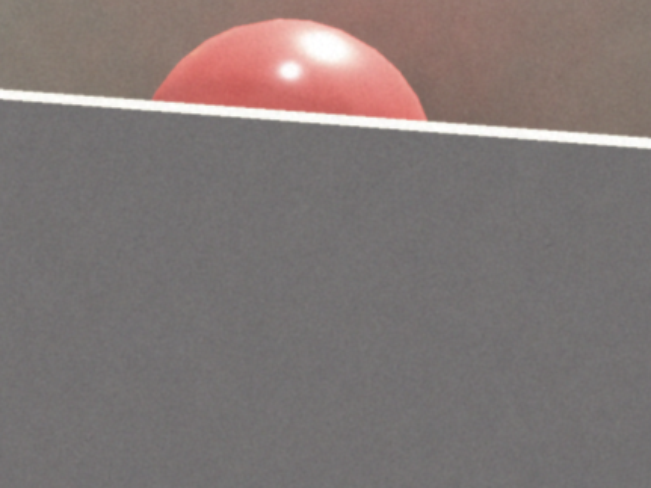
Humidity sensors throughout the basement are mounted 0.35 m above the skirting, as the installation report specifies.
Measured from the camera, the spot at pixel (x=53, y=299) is 0.427 m away.
